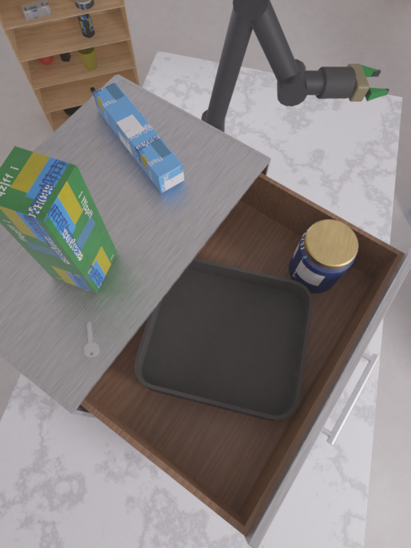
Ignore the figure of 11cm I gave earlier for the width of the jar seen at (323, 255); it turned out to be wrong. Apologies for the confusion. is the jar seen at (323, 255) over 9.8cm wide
nope

